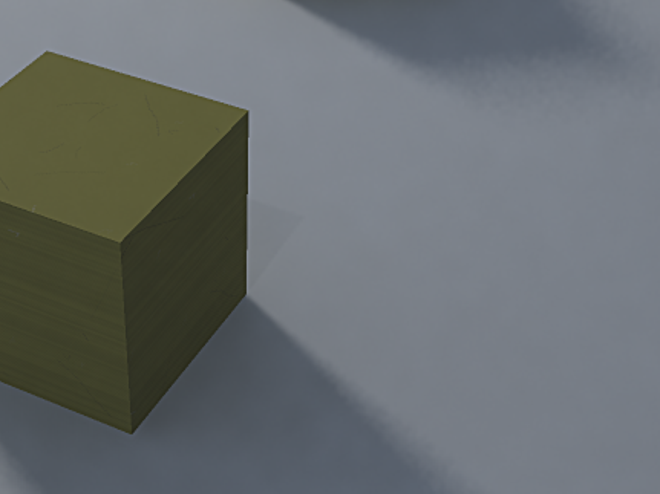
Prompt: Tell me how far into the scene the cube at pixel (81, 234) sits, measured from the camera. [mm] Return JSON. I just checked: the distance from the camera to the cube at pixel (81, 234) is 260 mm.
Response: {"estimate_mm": 260}

